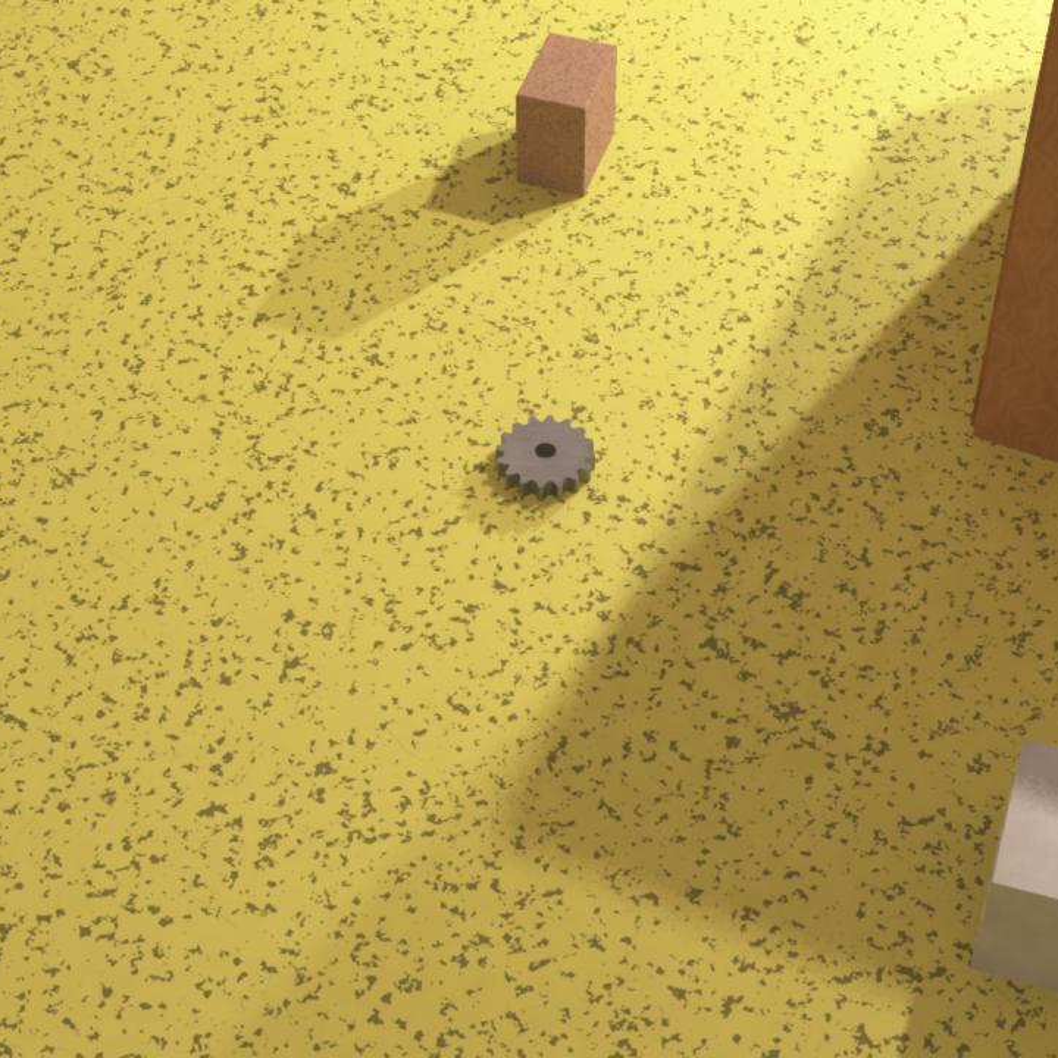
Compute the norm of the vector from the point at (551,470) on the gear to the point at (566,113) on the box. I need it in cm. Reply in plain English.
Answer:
Somewhere around 23cm.
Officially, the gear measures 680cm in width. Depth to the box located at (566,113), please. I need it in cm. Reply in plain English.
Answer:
It's roughly 132cm from the lens.
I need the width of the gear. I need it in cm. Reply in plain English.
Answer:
It looks closer to 5cm, so I'd double-check that 680cm.
